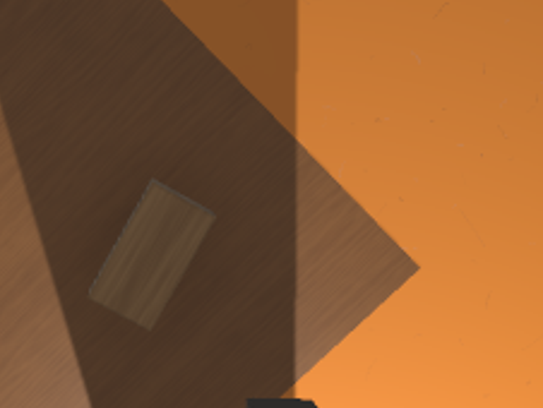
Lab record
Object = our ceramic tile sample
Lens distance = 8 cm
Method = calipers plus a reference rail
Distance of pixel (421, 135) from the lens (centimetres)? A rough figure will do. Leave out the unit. 44
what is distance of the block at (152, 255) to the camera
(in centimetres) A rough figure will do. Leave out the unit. 40
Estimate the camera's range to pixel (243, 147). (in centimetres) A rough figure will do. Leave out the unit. 42
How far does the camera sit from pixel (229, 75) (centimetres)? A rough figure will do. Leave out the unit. 42
